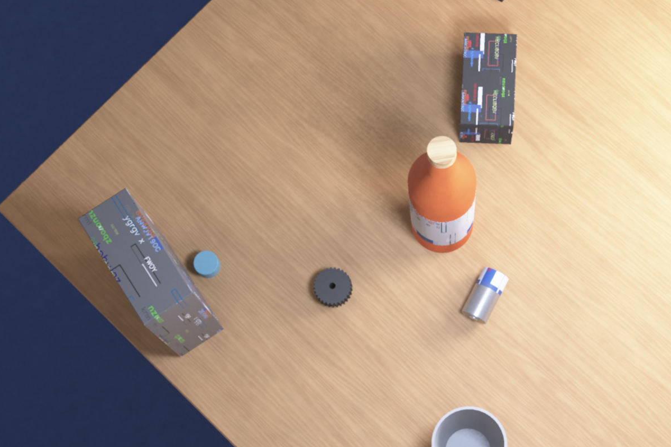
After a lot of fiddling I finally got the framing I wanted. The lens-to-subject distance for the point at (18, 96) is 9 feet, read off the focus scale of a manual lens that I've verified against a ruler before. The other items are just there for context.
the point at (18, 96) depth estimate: 9 feet
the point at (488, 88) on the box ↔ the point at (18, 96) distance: 4 feet
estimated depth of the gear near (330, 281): 6 feet
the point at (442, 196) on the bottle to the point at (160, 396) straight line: 4 feet
